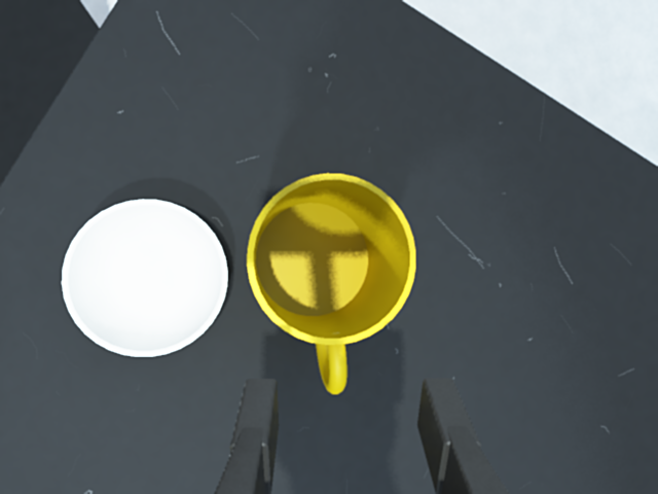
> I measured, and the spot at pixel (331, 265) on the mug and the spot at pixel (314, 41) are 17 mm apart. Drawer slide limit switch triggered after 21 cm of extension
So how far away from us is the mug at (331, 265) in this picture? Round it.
Roughly 31 cm from the viewpoint.
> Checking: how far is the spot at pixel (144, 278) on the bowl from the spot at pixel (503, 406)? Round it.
The distance is about 28 cm.
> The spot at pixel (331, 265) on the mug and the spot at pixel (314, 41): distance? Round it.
About 17 cm, going by the photo. Is 17 mm a typo?
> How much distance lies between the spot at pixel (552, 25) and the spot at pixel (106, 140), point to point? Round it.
Looks like 119 cm.
